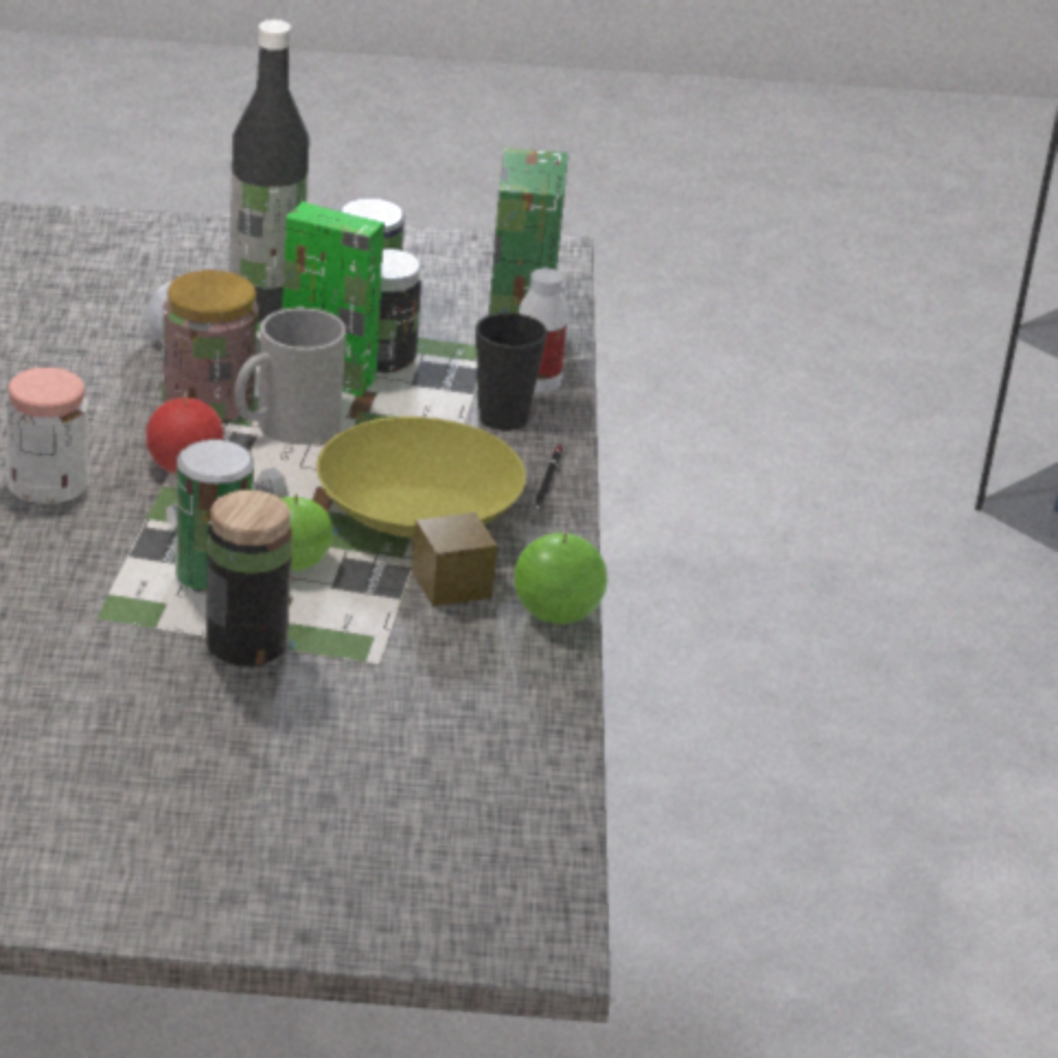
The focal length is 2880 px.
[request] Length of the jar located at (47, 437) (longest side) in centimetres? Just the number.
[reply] 12
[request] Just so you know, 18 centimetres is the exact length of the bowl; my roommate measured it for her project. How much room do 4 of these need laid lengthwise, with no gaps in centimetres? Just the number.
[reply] 72
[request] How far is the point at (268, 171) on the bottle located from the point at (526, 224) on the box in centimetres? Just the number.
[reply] 26
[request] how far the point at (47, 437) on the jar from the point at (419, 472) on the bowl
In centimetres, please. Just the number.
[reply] 36
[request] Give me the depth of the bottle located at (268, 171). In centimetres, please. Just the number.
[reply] 283
